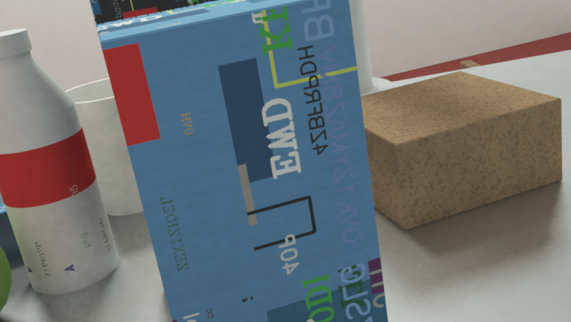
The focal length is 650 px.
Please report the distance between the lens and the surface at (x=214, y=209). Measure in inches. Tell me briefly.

Depth: 11 inches.

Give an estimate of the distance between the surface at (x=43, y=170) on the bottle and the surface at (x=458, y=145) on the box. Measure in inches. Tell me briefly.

Roughly 11 inches in a straight line.

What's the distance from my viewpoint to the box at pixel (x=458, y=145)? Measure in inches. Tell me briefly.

17.8 inches.

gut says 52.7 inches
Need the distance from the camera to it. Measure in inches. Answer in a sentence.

I'd say 17.8 inches.

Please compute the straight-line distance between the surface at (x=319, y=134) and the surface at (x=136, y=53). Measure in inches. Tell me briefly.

Straight line: 3.4 inches.

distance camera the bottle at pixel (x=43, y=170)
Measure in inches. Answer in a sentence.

Its depth is about 16.6 inches.

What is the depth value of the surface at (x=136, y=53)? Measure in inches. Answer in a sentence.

The depth is 9.9 inches.

